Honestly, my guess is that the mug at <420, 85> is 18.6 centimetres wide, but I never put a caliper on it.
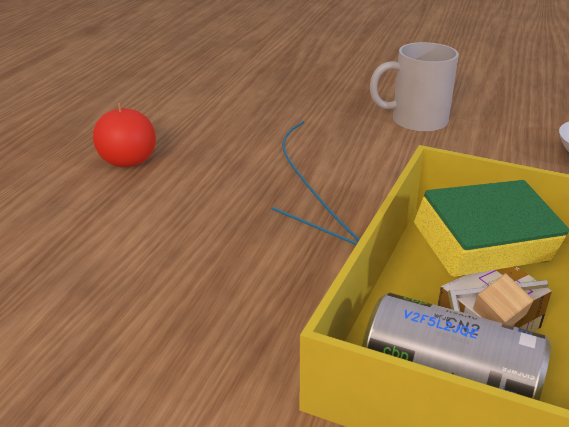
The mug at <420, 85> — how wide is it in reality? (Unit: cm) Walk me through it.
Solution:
Distance ≈ 82.5 cm
Edge pixels: (371, 78), (452, 90)
Apparent size = √((452 - 371)² + (90 - 78)²) = 82 px
Focal length ≈ 640 px
Physical size = distance × apparent size / focal length = 82.5 × 82 / 640 = 10.6 cm
